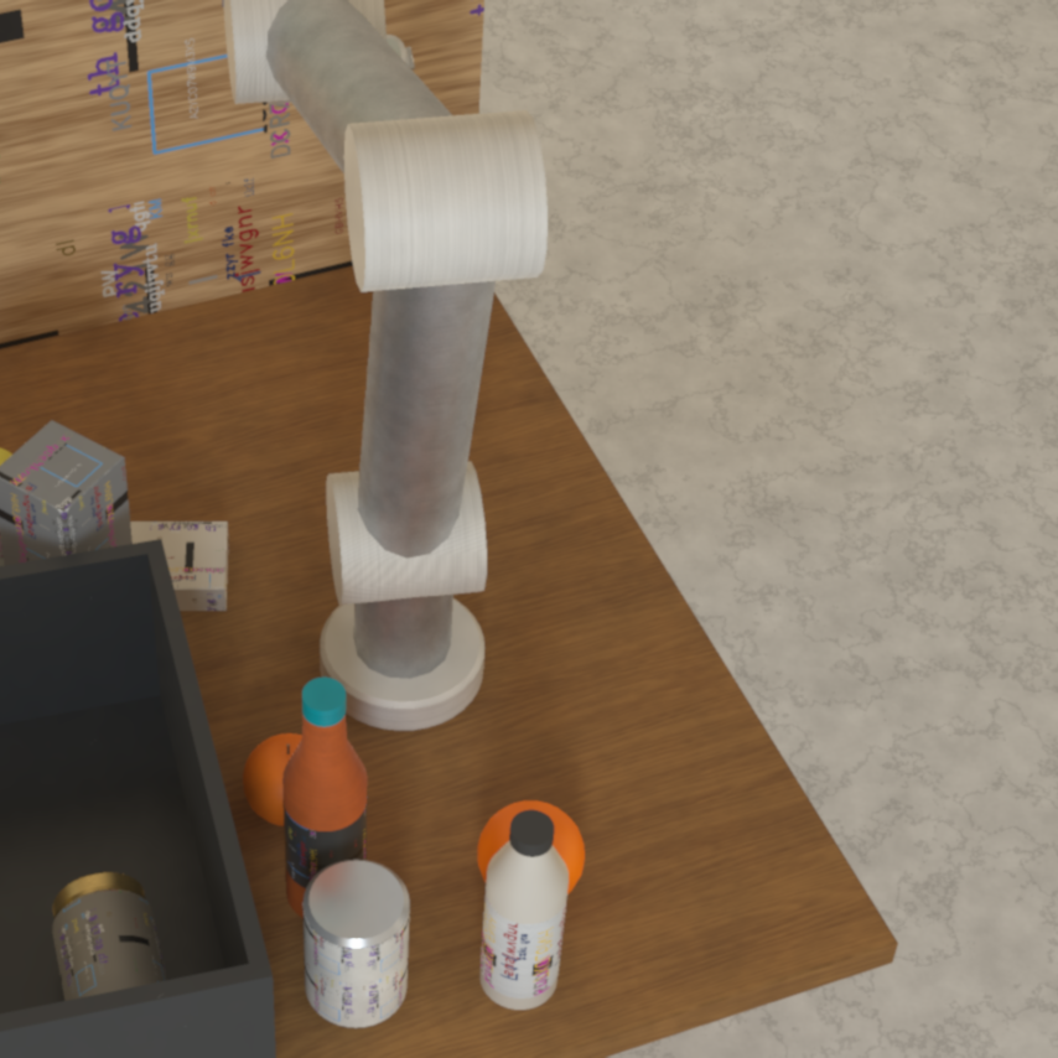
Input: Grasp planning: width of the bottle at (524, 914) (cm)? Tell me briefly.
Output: 5 cm or so.
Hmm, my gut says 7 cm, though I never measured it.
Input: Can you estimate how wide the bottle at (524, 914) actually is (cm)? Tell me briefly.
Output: 5 cm, roughly.
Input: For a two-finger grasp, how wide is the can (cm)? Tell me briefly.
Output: 7 cm wide.
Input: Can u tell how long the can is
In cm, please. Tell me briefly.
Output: 12 cm end to end.
